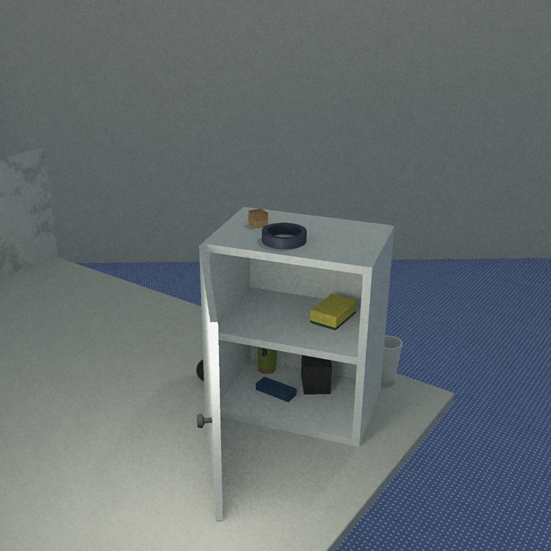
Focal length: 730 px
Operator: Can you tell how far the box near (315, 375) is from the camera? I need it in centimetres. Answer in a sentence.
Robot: It's about 181 centimeters away.
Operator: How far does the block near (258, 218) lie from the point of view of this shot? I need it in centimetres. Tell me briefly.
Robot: 167 centimeters.
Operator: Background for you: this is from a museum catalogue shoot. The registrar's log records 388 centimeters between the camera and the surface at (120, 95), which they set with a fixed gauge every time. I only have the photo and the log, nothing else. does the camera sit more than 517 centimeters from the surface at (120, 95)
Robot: no
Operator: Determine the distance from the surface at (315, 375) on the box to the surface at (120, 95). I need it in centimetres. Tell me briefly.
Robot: Straight line: 257 centimeters.
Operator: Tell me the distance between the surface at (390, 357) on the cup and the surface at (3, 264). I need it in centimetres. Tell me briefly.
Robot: Straight line: 137 centimeters.
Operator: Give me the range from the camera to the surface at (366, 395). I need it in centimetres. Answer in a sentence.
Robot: The camera is 167 centimeters from the surface at (366, 395).
